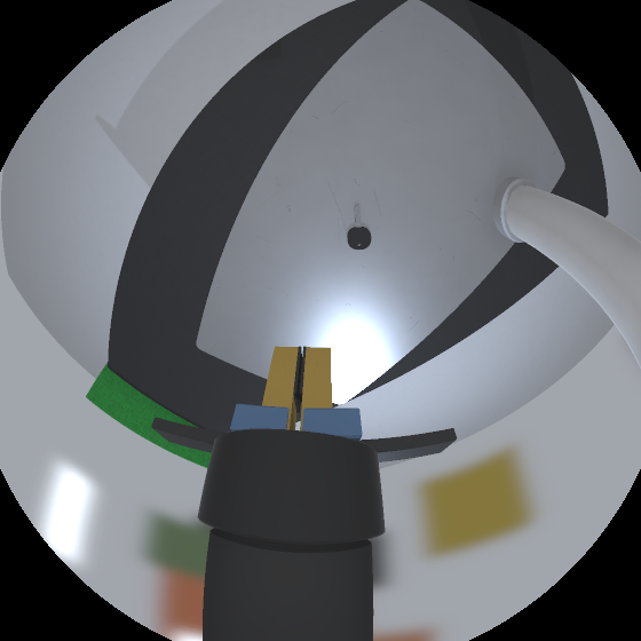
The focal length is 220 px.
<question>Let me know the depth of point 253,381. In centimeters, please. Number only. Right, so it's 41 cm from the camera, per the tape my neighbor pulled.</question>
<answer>41</answer>
